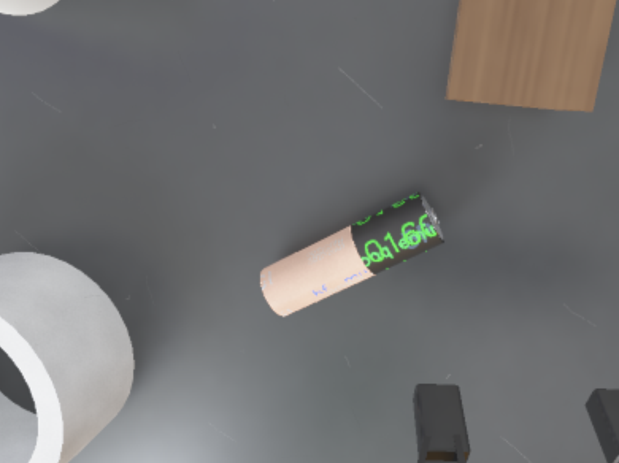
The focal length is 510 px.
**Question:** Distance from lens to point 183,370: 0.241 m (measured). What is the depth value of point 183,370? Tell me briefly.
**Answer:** 0.241 m.

